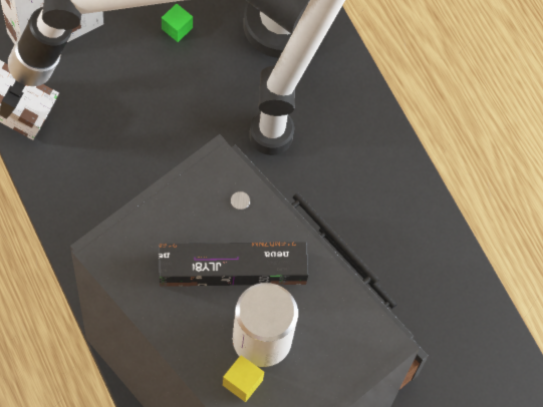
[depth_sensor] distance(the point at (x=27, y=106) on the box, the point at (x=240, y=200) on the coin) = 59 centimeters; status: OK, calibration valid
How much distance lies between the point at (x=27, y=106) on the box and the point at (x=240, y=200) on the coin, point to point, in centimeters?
59 centimeters

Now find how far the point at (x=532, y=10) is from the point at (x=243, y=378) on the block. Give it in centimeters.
approx. 210 centimeters

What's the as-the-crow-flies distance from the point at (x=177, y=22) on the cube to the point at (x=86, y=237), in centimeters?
approx. 74 centimeters

